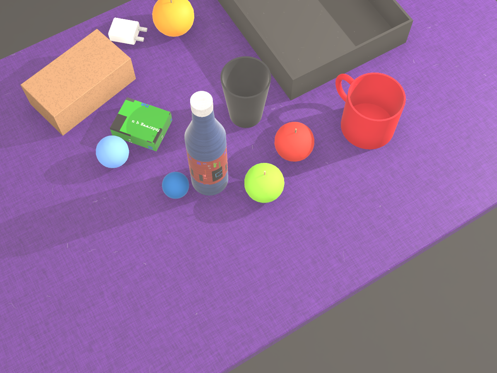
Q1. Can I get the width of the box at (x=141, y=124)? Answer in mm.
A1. 85

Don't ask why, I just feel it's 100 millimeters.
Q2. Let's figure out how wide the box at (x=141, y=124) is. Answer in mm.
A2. 85

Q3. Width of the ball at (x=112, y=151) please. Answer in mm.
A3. 51

